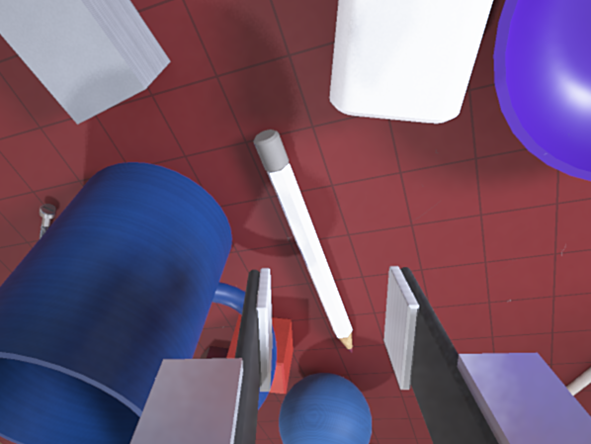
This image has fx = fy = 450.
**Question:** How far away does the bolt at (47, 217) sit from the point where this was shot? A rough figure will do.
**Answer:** 22 centimeters

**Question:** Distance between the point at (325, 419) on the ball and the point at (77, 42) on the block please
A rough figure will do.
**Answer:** 22 centimeters

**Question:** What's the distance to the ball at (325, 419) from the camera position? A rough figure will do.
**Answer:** 25 centimeters

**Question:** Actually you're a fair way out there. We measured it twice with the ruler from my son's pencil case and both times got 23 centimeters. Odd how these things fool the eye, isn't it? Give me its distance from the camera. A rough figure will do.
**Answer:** 23 centimeters

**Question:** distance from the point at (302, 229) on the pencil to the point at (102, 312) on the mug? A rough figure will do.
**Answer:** 8 centimeters

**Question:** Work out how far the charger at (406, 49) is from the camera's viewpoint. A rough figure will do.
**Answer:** 11 centimeters

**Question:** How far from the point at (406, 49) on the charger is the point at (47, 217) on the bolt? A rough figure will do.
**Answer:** 17 centimeters

